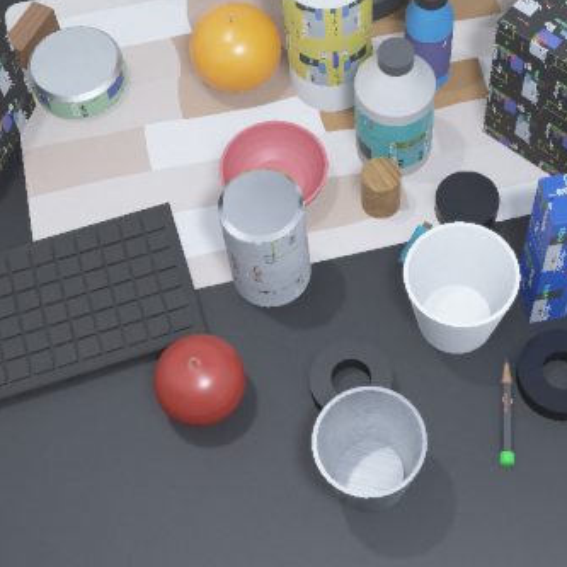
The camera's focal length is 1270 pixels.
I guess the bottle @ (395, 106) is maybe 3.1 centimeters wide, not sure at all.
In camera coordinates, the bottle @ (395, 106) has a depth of 103.2 centimeters.
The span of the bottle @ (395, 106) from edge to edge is 6.5 centimeters.
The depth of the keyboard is 102.5 centimeters.
